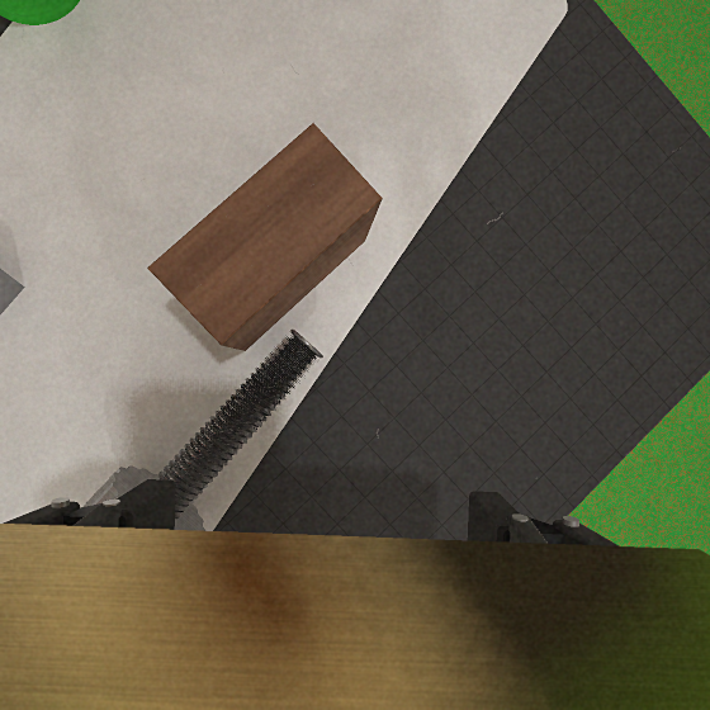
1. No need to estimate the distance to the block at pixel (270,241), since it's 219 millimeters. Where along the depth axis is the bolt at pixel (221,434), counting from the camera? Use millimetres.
That's 252 millimeters.
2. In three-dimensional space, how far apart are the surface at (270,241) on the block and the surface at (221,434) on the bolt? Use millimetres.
It comes to 113 millimeters.
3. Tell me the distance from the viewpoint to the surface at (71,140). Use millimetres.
The depth is 287 millimeters.
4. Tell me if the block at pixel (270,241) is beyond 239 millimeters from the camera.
No
